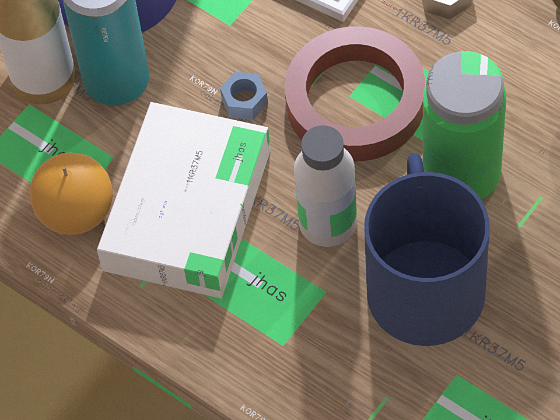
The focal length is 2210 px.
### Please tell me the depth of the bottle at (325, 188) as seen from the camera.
1.59m

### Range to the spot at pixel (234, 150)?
1.67m

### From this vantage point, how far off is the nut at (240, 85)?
1.73m

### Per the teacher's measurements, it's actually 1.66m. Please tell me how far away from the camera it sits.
1.66m

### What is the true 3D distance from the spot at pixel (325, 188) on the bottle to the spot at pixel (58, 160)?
0.2m

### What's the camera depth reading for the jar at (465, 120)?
1.51m

